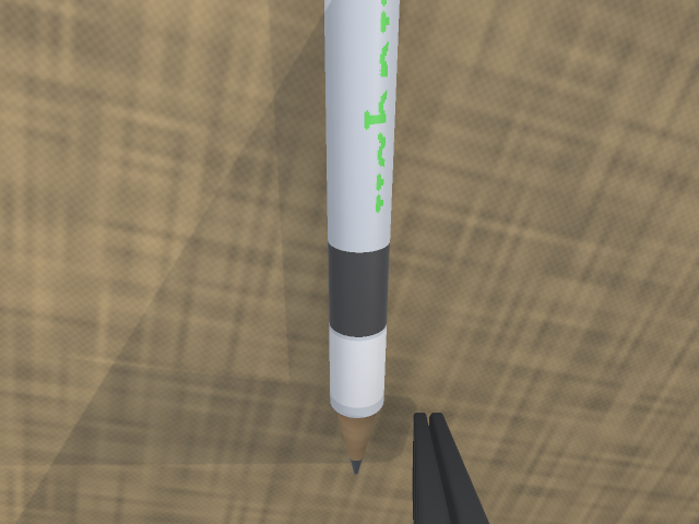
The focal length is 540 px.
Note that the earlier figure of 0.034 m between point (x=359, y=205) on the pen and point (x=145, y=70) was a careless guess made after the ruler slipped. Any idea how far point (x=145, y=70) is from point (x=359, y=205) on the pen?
Roughly 0.031 m
